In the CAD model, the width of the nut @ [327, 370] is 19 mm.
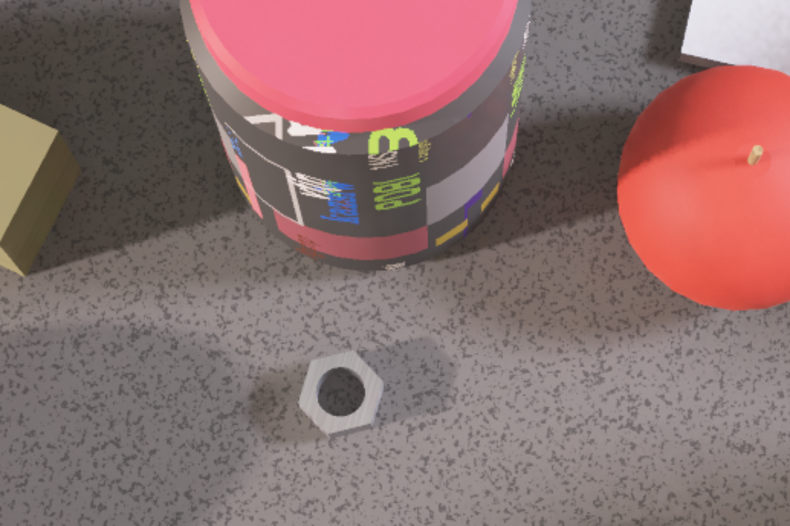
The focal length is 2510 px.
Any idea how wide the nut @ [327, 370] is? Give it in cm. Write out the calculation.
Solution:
True size: about 1.9 cm, as given
Answer: 1.9 cm
